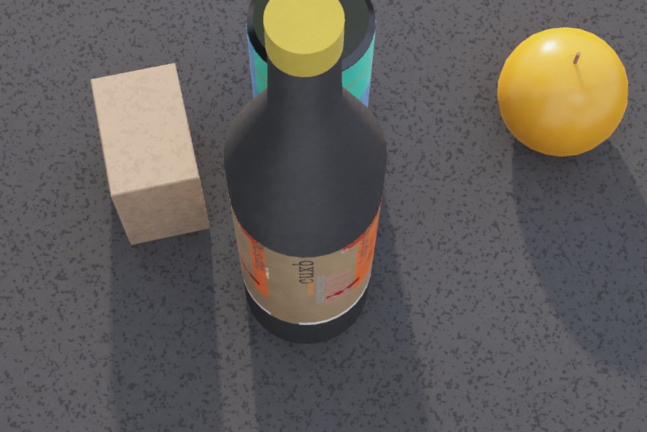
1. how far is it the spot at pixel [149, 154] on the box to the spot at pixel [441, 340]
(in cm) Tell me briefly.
Straight line: 21 centimeters.
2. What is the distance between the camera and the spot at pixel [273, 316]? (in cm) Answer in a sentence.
That's 64 centimeters.
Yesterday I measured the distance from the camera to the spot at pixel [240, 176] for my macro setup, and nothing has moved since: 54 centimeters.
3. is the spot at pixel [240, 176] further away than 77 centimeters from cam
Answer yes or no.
No.
